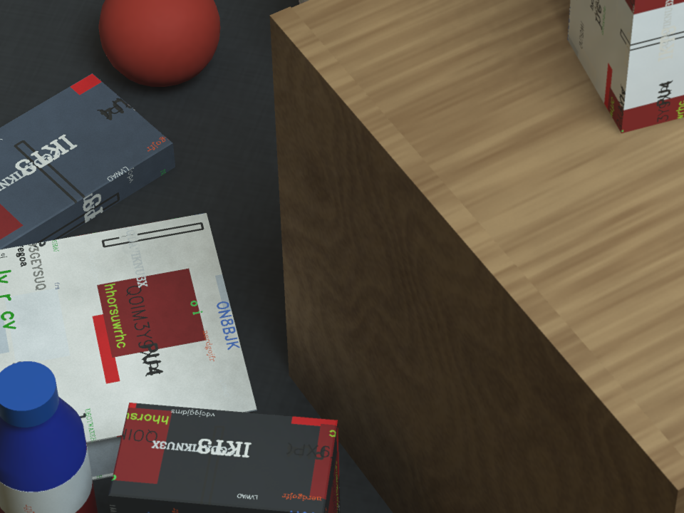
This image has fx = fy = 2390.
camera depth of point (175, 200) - 138.8cm.
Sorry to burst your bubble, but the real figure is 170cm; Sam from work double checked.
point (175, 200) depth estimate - 170cm.
